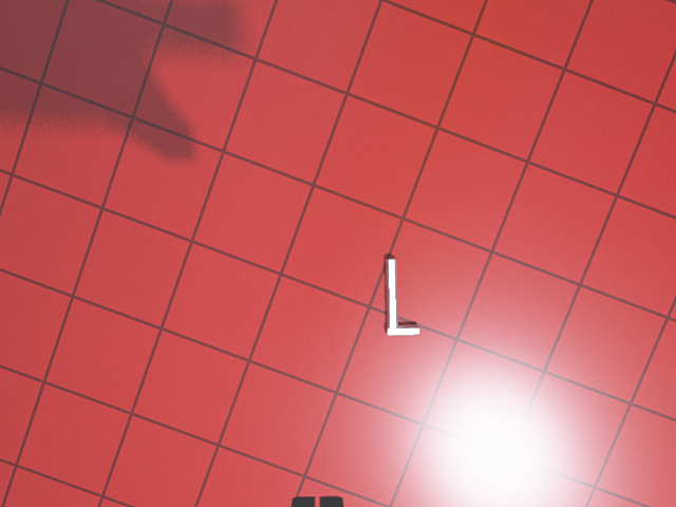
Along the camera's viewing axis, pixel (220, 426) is 259 millimetres out.
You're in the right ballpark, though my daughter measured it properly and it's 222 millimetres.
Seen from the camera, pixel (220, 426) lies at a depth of 222 millimetres.
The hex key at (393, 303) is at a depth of 214 millimetres.
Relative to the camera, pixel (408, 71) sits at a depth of 210 millimetres.
